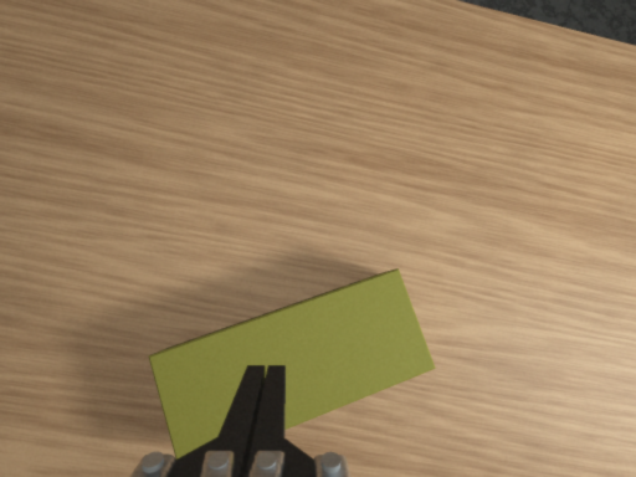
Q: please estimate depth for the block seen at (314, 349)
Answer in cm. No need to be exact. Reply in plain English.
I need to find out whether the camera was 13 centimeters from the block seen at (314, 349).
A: Around 17 centimeters.
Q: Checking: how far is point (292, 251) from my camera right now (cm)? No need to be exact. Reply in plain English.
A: About 21 centimeters.
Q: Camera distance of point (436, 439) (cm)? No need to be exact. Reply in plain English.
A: The depth is 20 centimeters.
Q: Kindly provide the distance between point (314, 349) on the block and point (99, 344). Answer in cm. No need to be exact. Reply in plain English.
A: About 12 centimeters, straight-line.
